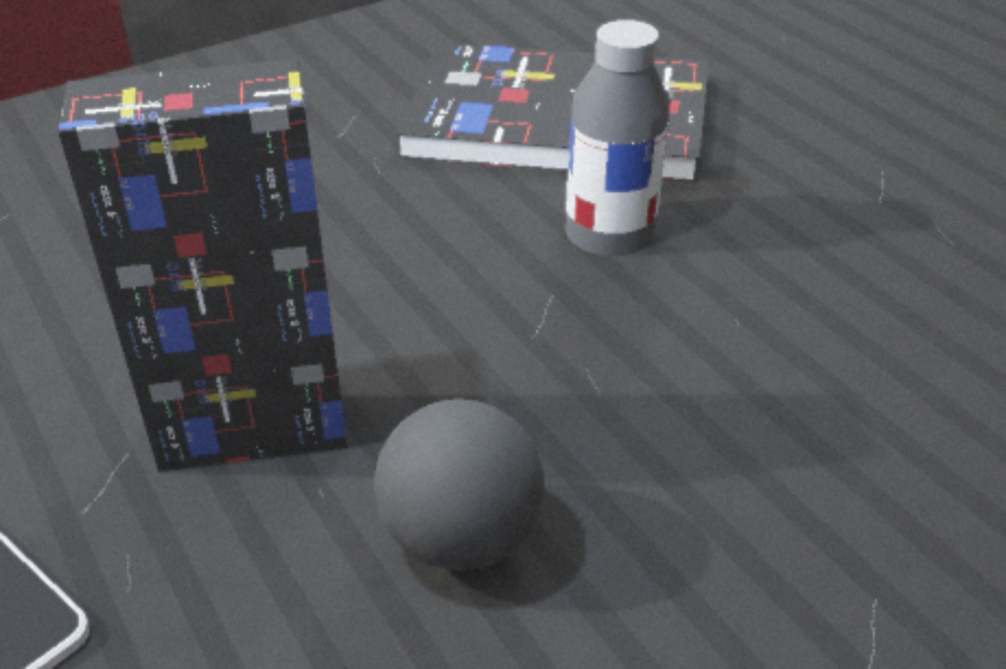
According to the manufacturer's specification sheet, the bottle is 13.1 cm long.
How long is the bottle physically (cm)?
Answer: It's 13.1 cm.
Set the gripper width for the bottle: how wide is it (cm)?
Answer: 5.2 cm
